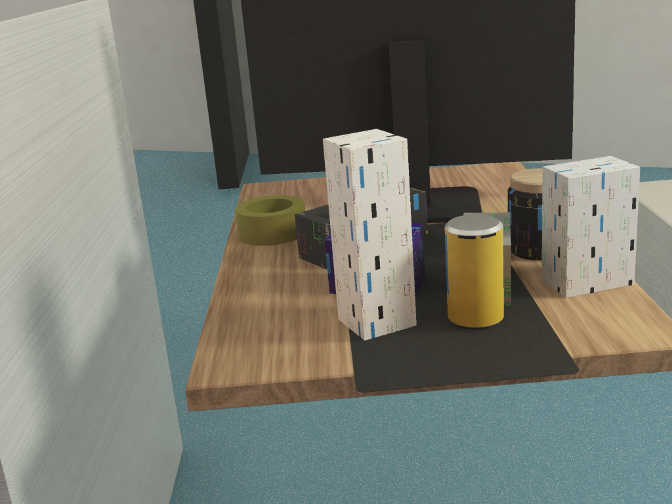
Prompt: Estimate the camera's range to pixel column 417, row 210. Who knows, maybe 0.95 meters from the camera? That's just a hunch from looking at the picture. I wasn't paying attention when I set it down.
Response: Depth: 1.267 meters.

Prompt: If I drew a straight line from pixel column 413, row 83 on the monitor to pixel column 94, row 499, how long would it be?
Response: Somewhere around 0.797 meters.

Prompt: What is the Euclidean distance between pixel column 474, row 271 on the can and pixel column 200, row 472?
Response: Estimated: 1.062 meters.

